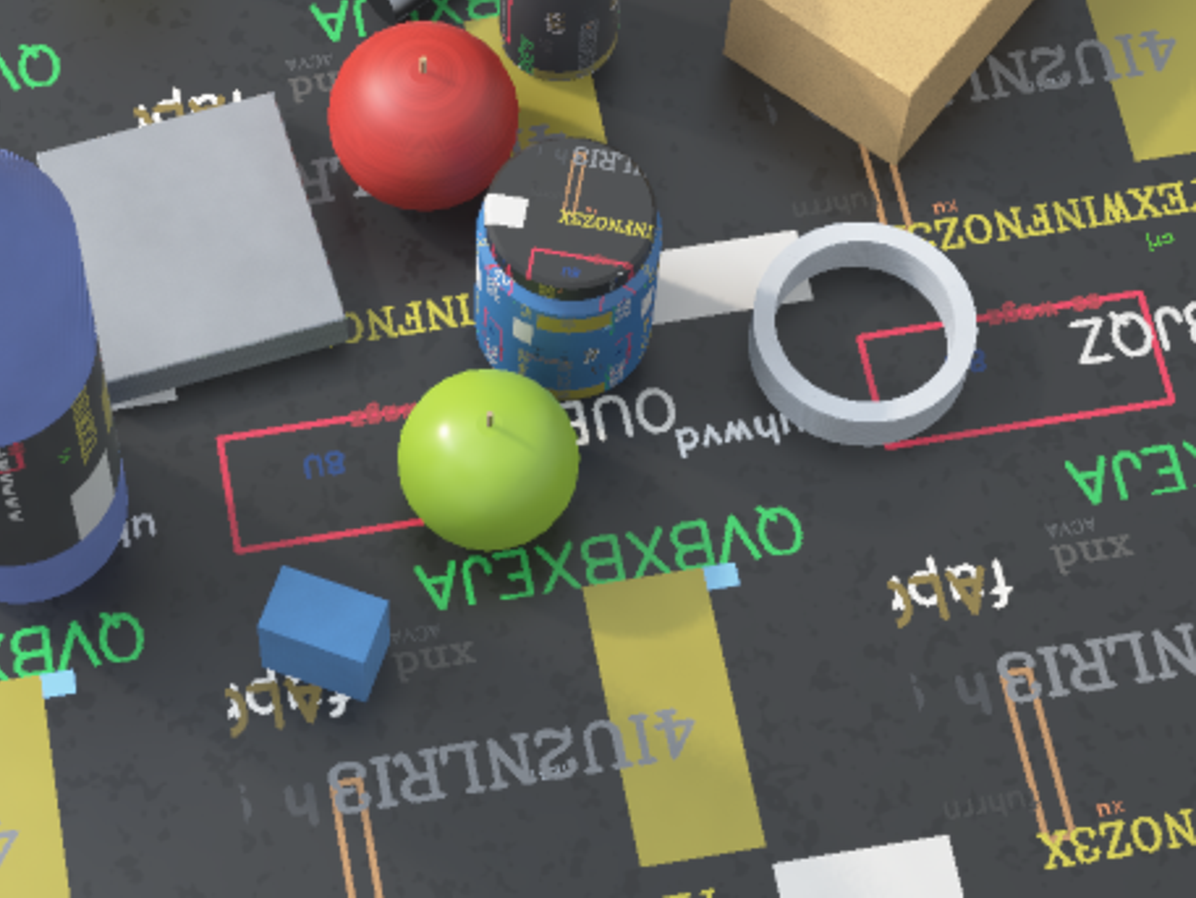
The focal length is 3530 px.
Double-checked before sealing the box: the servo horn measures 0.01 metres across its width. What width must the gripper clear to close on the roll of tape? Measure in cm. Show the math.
Distance from the camera ~ 148.5 cm
Opposite edges: (749, 333), (974, 333)
Size in the image = 974 - 749 = 225 px
Physical size = distance from the camera * size in the image / focal length = 148.5 * 225 / 3530 = 9.5 cm
